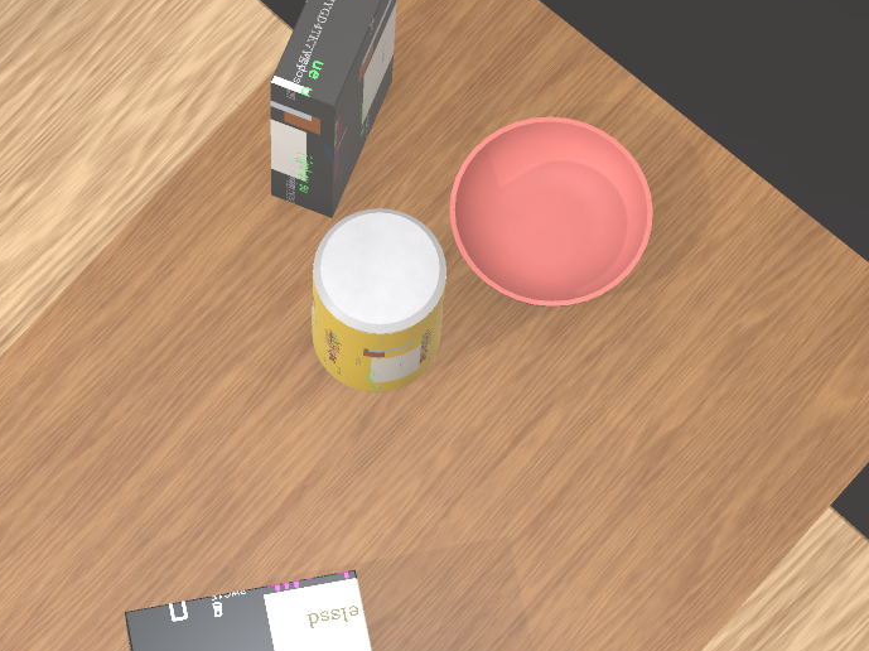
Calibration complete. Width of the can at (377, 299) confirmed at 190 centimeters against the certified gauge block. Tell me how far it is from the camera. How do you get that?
190 centimeters can't be right, so I'll go by the picture.
True size ≈ 7.2 cm
Edges: (314, 298), (443, 301)
Apparent size = √((443 - 314)² + (301 - 298)²) = 129 px
Focal length ≈ 4230 px
Distance from the camera = focal length · true size / apparent size = 4230 · 7.2 / 129 = 236.1 cm
